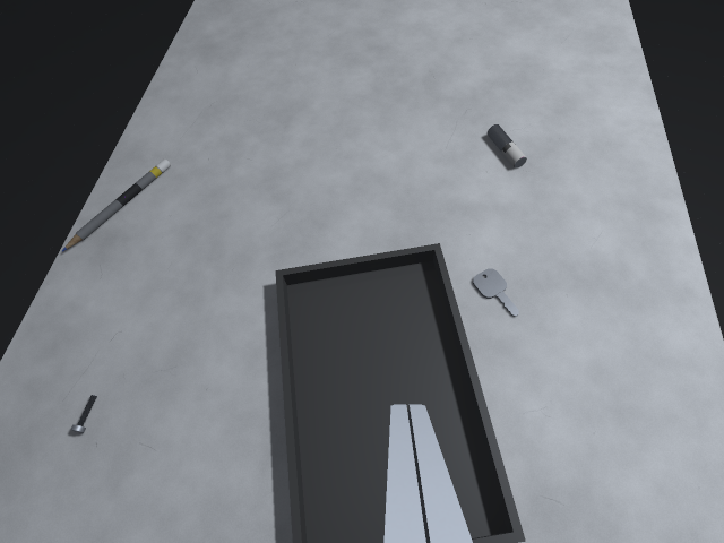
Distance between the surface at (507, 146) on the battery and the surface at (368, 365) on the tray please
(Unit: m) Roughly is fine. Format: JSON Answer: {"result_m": 0.25}
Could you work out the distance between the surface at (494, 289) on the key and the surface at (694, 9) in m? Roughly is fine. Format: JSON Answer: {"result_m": 2.41}
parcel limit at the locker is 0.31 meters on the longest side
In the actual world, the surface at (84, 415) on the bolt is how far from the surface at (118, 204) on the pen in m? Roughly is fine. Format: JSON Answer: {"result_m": 0.2}
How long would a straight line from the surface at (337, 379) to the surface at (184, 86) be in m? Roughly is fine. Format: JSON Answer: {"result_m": 0.41}
